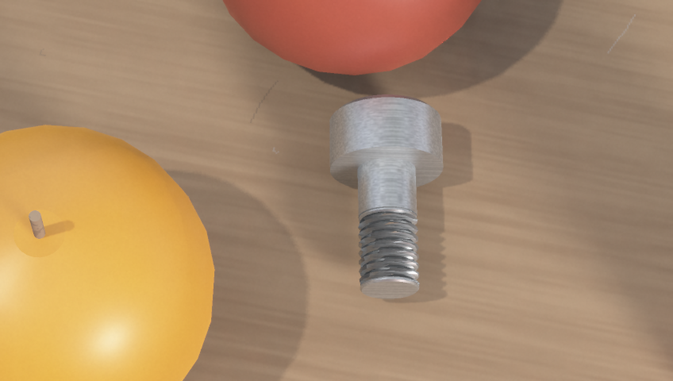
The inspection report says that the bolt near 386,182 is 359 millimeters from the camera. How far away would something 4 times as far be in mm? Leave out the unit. 1436
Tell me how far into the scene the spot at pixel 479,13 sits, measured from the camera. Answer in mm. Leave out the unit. 408
